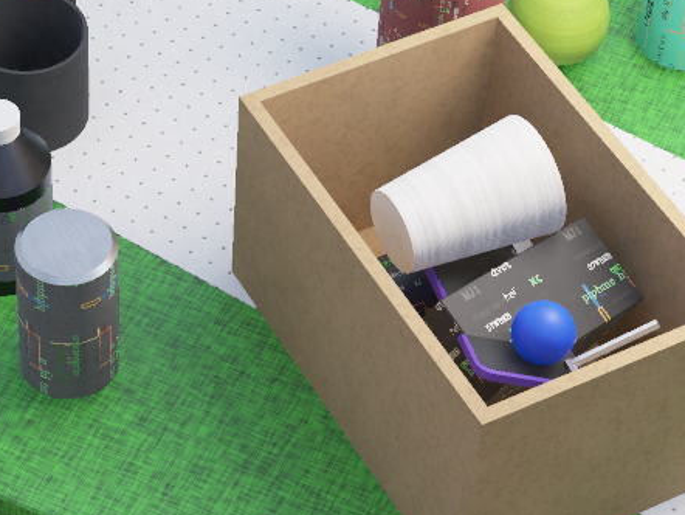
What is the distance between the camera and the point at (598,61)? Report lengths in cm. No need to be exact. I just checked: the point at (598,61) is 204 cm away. 204 cm.
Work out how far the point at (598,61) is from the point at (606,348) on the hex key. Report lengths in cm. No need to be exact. 41 cm.
